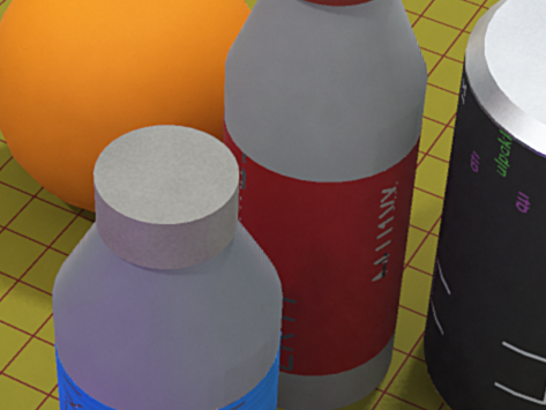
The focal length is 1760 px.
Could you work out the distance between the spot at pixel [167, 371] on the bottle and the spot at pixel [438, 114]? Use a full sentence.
As the crow flies, the spot at pixel [167, 371] on the bottle to the spot at pixel [438, 114] is 21.7 centimeters.
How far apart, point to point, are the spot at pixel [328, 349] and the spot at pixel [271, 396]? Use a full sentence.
A string stretched from the spot at pixel [328, 349] to the spot at pixel [271, 396] would measure 5.9 centimeters.
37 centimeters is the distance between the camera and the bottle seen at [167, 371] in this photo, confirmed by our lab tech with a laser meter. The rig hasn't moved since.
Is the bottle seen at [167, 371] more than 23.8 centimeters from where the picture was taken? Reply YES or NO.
YES
